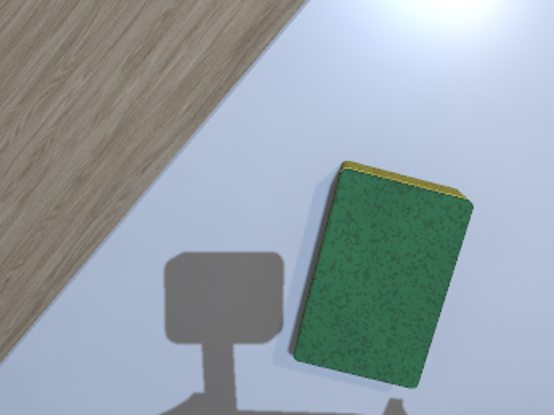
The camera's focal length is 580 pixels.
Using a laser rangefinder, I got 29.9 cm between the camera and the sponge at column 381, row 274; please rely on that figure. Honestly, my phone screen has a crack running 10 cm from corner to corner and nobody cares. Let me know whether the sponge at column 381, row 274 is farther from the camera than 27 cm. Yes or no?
yes
